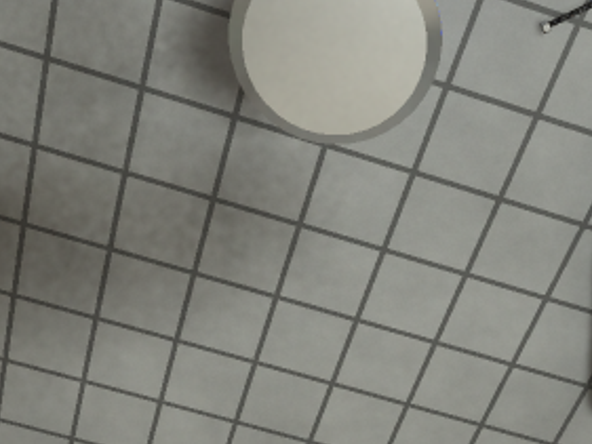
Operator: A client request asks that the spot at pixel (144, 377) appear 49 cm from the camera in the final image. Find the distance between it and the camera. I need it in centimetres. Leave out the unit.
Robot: 40.5
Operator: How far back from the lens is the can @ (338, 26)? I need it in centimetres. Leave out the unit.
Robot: 18.5
